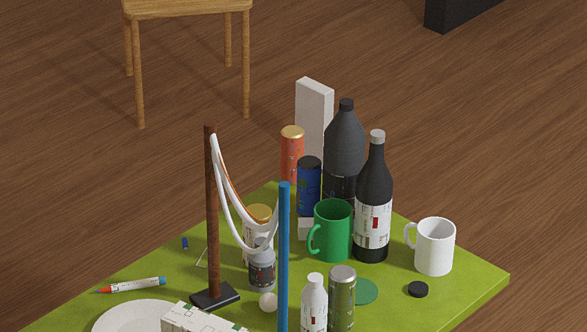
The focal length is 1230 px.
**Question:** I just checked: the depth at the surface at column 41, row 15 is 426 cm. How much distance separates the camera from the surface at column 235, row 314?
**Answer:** approximately 204 cm

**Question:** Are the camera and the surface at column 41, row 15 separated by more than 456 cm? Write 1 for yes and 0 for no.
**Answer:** 0

